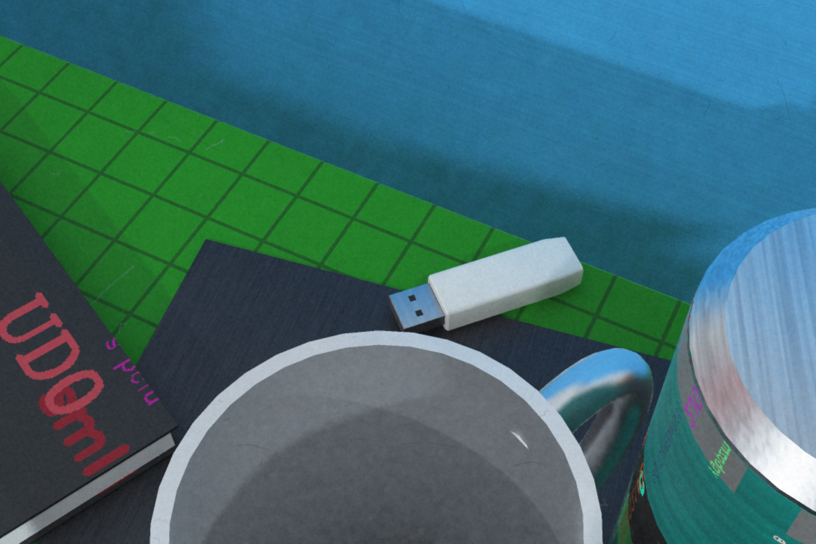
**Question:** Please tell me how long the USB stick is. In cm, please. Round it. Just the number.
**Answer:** 5

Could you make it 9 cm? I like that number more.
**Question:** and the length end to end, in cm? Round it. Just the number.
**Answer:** 5

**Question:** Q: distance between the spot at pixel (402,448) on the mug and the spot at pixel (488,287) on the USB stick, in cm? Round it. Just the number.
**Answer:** 8

